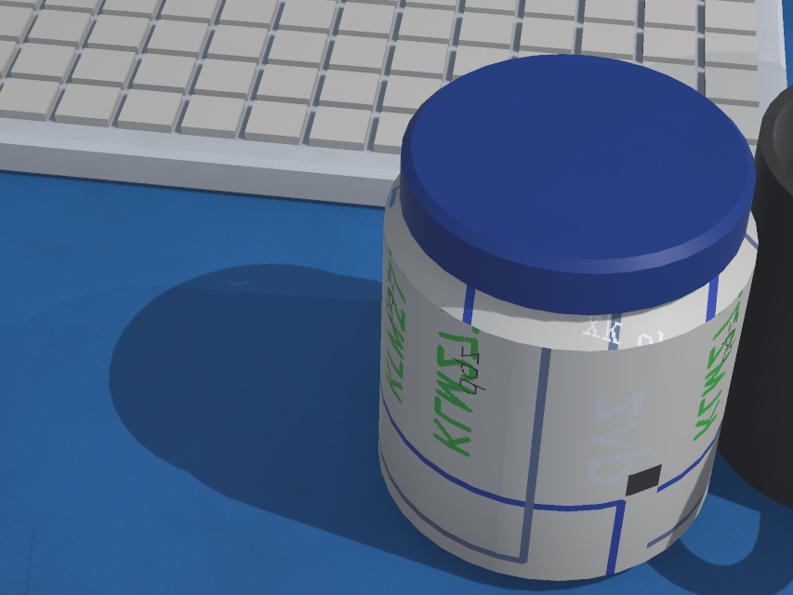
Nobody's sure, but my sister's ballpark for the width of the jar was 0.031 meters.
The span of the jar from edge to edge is 0.079 meters.
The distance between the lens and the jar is 0.358 meters.
